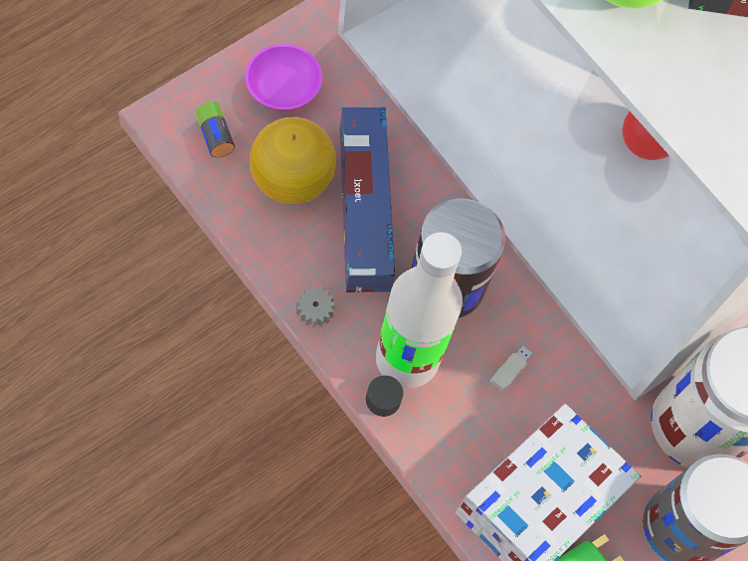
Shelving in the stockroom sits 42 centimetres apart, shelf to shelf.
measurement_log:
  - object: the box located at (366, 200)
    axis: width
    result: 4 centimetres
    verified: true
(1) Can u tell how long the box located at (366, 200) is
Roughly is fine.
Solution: 16 centimetres.
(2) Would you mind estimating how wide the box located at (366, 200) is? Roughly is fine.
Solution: From what you told me, 4 centimetres.
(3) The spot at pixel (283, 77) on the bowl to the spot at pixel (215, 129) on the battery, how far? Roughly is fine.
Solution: It comes to 9 centimetres.
